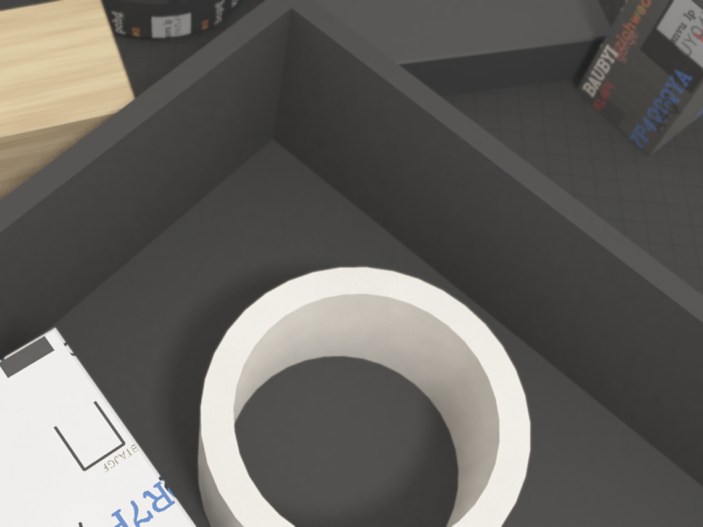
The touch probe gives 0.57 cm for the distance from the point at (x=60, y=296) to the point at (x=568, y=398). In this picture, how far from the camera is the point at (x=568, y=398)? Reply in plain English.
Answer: Depth: 34.5 cm.
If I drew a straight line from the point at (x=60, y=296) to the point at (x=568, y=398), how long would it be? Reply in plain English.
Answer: Roughly 17.4 cm. The 0.57 cm figure must have the wrong number or unit.
